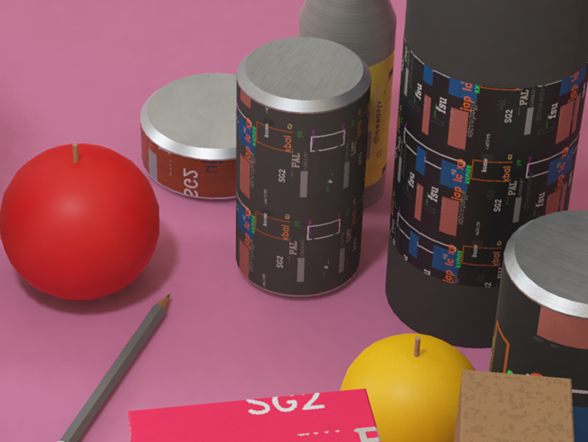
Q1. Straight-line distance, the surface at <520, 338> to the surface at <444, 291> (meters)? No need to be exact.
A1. 0.1

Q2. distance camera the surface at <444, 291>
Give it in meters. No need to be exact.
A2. 0.82

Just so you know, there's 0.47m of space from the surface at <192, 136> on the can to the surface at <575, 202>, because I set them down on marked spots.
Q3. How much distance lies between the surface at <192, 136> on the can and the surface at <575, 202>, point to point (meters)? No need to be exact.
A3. 0.47

